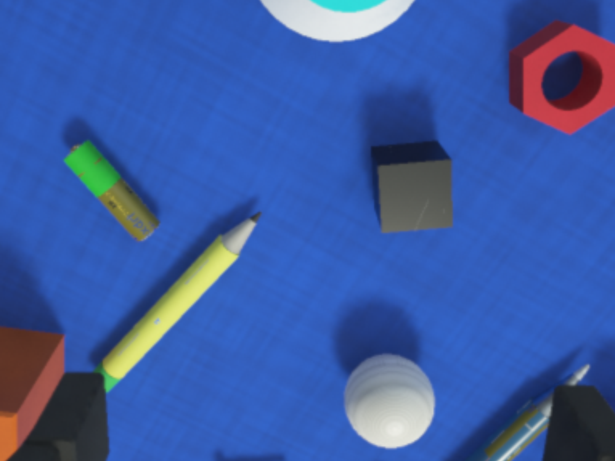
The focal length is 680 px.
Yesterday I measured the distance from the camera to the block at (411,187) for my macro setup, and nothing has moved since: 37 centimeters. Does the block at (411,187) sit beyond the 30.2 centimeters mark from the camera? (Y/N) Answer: Y
